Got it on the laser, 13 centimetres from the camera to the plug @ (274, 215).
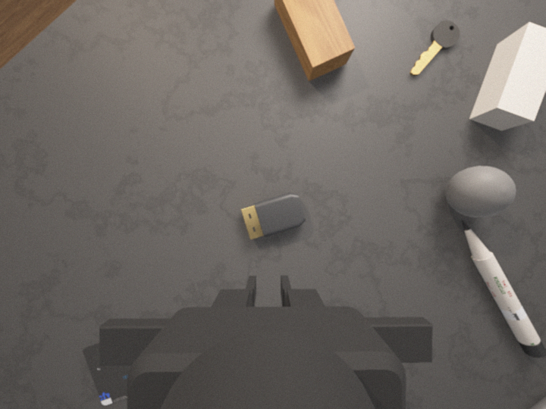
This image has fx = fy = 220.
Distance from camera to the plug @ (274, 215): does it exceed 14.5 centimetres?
no
